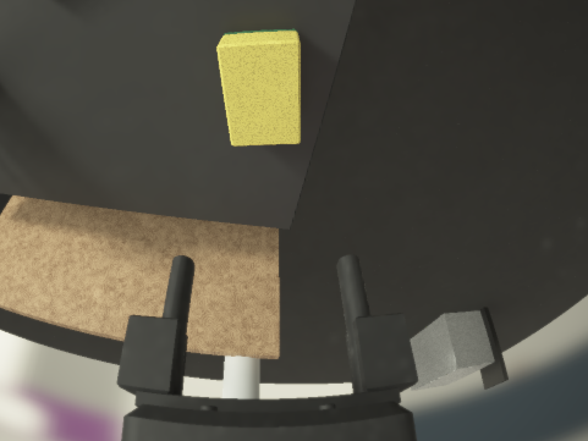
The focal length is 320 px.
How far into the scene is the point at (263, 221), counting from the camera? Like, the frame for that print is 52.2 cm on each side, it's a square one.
I'd say 43.4 cm.
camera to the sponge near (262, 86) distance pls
About 24.4 cm from the camera.
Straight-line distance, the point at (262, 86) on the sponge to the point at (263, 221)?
Roughly 22.1 cm in a straight line.
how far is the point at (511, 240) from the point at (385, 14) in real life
Approximately 153.8 cm.
